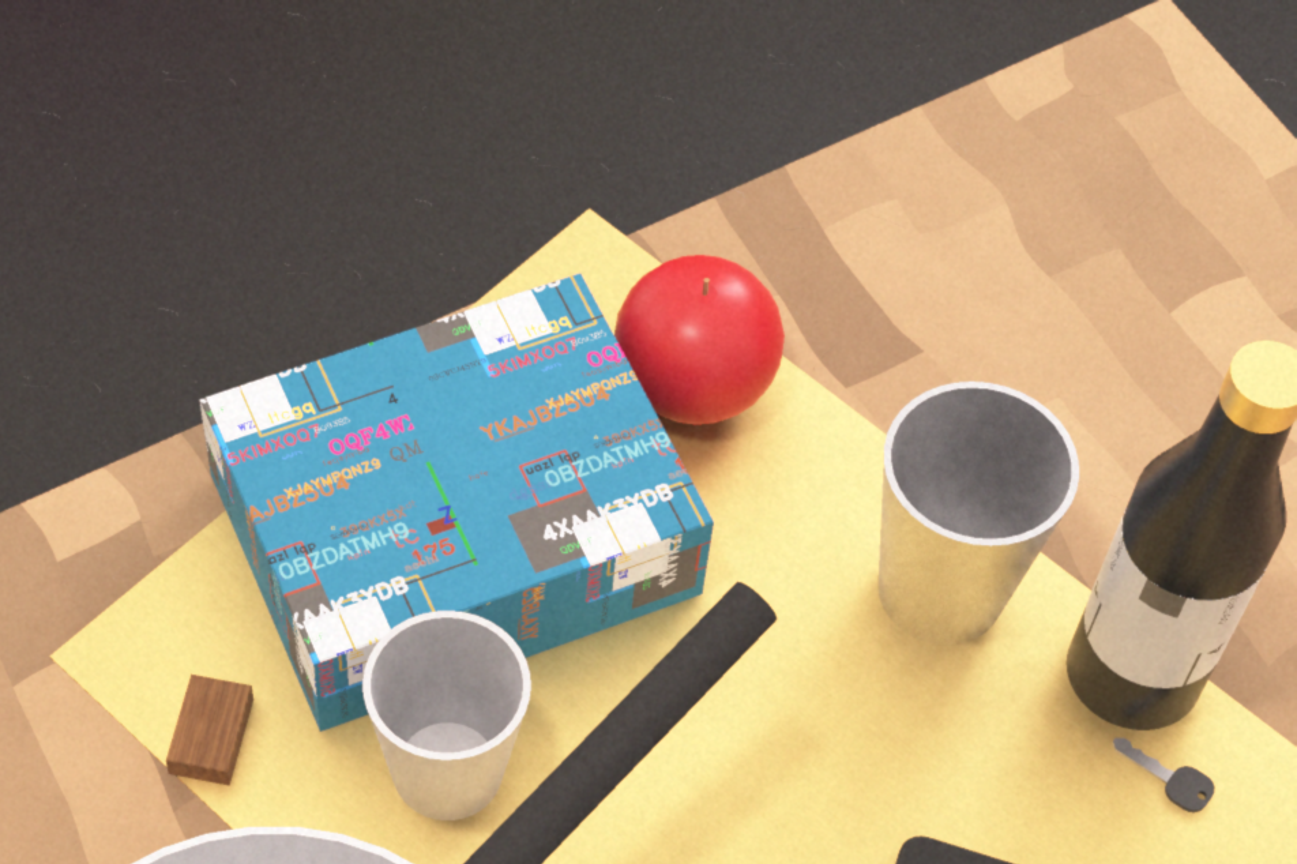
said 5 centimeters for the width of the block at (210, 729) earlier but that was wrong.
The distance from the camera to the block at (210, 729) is 115.1 centimeters.
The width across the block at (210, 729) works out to 2.9 centimeters.
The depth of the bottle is 104.1 centimeters.
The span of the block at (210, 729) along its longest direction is 4.6 centimeters.
